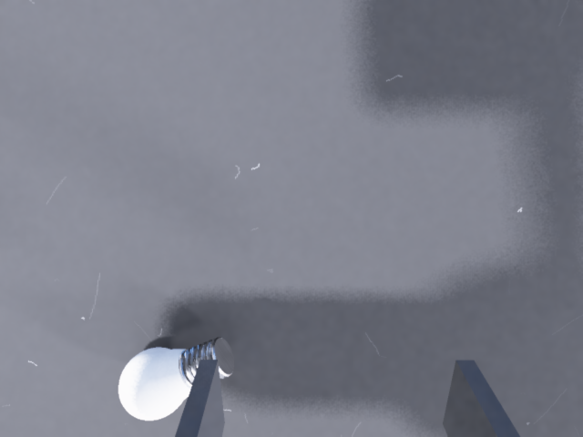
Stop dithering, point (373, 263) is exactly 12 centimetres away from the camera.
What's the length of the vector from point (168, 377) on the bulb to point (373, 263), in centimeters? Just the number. 7.6
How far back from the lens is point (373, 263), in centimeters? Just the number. 12
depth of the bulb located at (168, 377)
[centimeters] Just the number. 11.8
